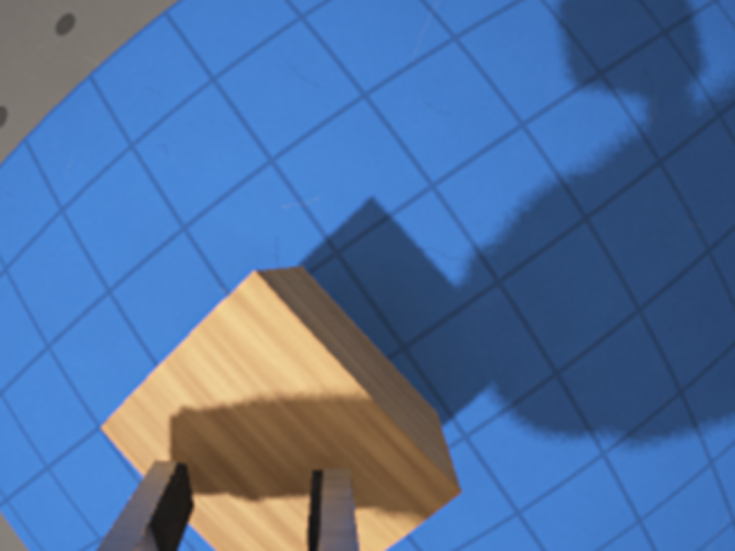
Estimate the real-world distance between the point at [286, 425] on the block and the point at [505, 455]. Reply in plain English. Approximately 0.096 metres.
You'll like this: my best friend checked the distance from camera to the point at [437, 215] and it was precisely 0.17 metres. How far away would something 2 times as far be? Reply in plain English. That would be 0.34 metres.
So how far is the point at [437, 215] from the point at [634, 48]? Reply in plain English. Straight line: 0.106 metres.
